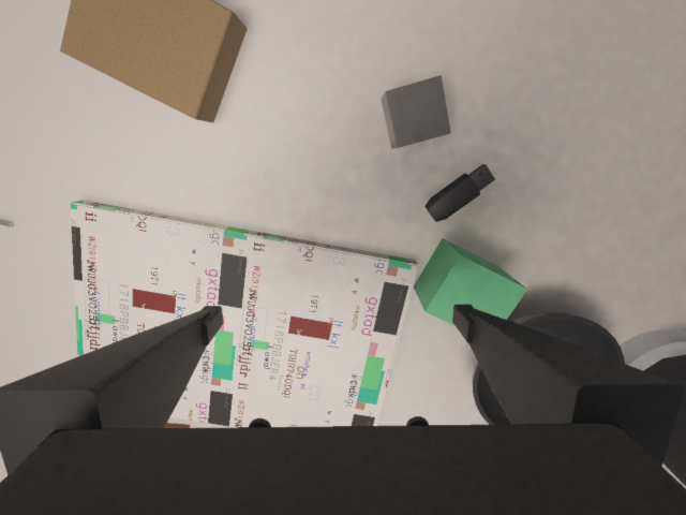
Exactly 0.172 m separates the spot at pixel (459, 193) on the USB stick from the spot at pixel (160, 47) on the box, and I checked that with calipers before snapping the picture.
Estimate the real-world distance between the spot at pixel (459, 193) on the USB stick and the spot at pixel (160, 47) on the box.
0.172 m

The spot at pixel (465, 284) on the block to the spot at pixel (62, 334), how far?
Approximately 0.273 m

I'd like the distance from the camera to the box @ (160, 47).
Approximately 0.169 m

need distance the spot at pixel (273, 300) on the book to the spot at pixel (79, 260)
Approximately 0.123 m

